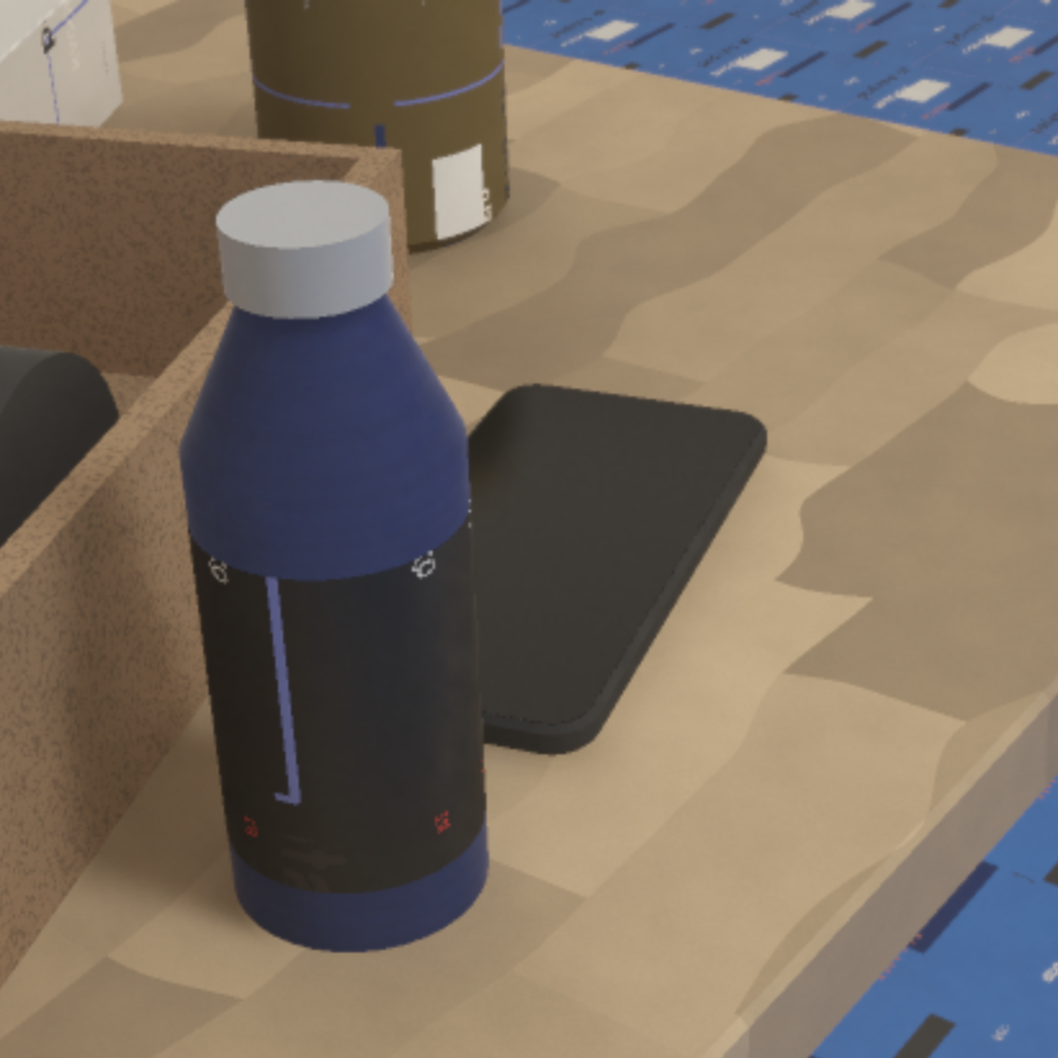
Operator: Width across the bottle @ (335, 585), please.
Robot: I'd estimate 51 mm.
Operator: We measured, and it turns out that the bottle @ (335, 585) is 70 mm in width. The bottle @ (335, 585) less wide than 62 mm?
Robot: no
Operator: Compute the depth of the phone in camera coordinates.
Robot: The depth is 780 mm.
